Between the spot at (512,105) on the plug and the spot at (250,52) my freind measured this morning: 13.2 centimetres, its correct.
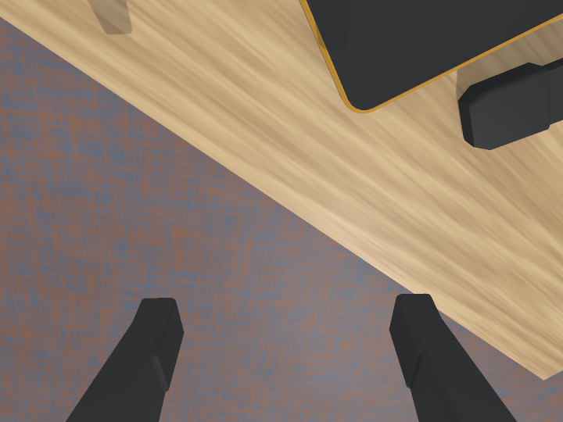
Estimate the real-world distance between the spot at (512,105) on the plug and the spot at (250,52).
13.2 centimetres.
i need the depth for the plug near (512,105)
Approximately 17.6 centimetres.
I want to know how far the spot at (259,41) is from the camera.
Approximately 17.4 centimetres.
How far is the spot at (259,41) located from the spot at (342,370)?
Approximately 27.7 centimetres.
